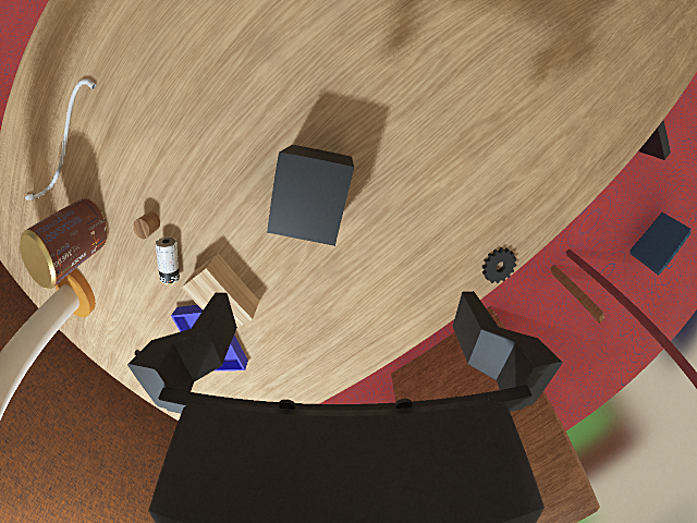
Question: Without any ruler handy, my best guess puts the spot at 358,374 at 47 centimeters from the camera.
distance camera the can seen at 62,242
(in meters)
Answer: 0.203

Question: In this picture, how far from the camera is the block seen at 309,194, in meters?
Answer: 0.217

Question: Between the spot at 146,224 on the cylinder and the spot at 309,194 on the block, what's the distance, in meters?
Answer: 0.196

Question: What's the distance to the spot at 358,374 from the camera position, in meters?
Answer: 0.404

